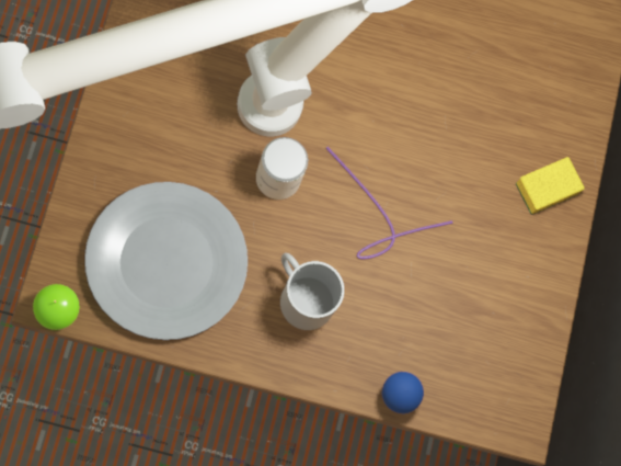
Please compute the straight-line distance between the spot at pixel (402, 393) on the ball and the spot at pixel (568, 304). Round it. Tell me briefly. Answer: Straight line: 1 ft.
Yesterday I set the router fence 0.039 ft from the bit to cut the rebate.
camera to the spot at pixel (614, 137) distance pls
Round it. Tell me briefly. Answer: Approximately 9 ft.
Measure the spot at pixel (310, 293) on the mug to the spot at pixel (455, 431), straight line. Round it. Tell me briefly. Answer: ~1 ft
